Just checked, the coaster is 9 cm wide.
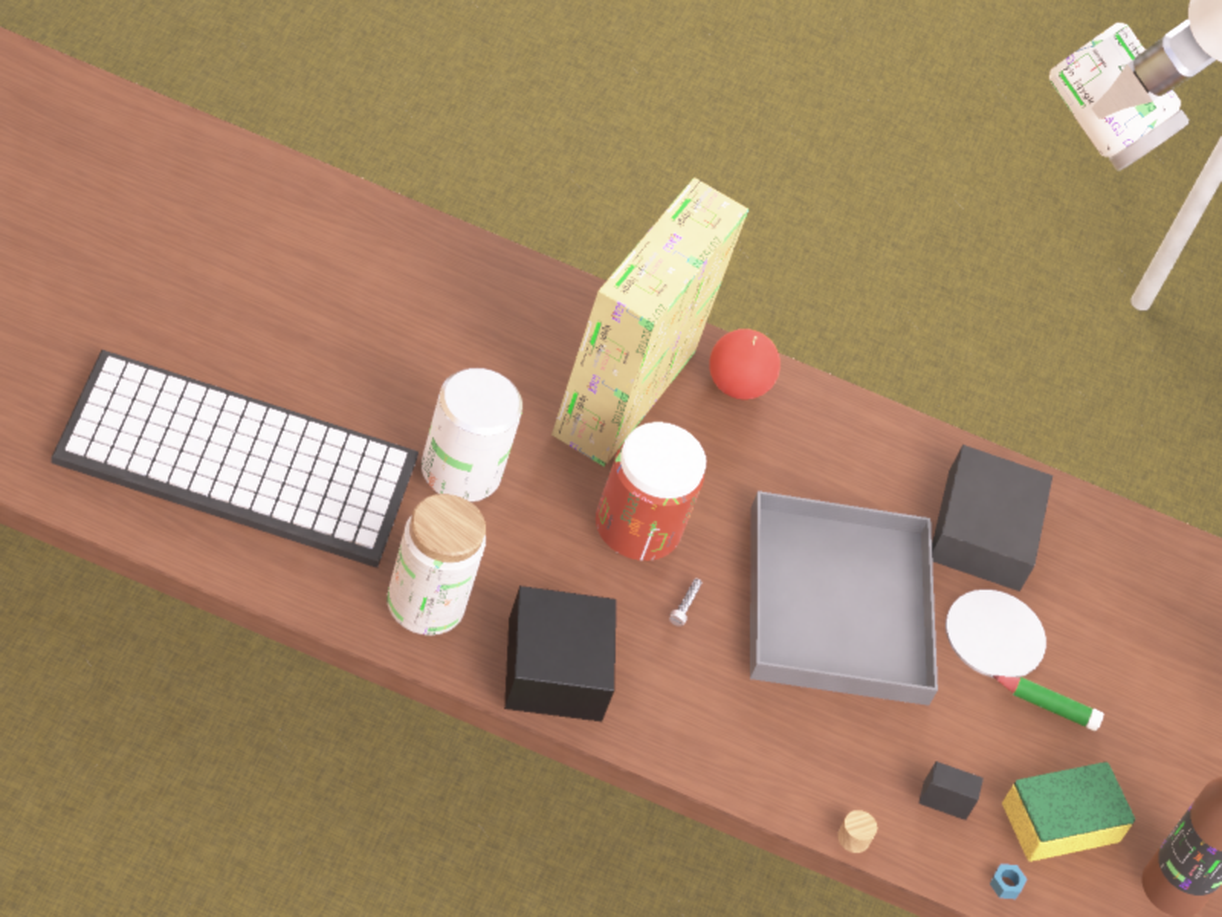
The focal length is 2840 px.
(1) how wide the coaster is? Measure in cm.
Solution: 9 cm
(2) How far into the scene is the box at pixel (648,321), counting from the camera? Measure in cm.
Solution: approximately 240 cm
